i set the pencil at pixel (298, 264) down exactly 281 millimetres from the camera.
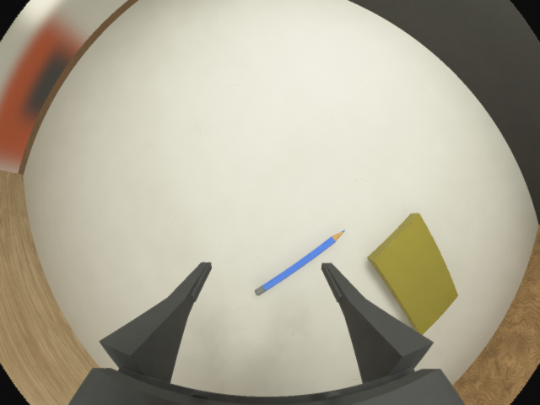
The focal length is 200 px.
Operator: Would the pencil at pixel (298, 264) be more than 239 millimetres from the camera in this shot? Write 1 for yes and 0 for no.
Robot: 1
